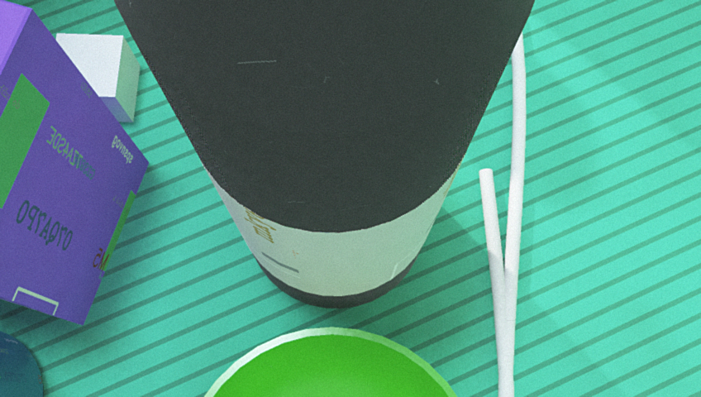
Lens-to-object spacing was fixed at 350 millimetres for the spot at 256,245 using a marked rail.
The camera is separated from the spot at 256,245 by 350 millimetres.
